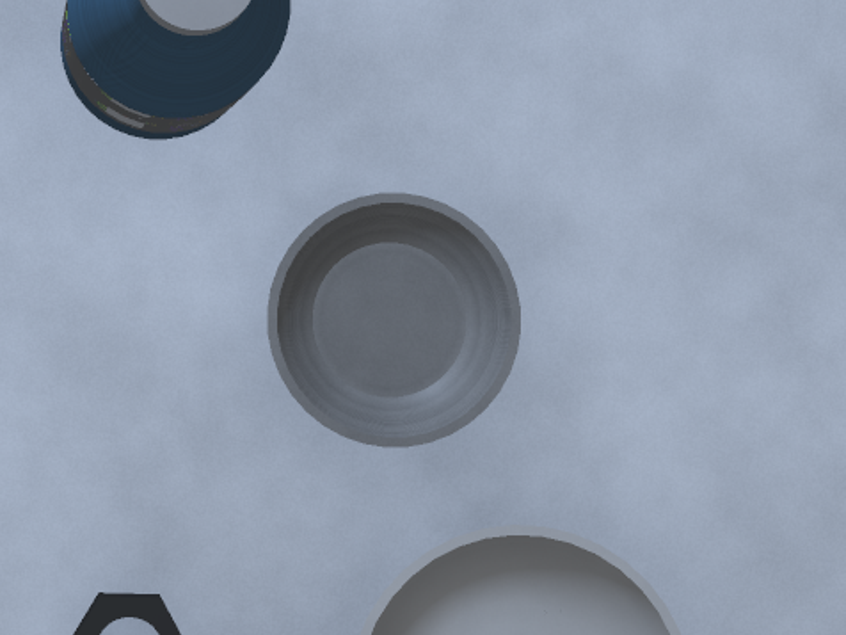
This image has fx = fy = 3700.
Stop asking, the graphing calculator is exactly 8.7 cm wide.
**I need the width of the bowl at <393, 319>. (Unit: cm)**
7.6 centimetres

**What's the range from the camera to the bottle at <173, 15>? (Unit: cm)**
90.4 centimetres

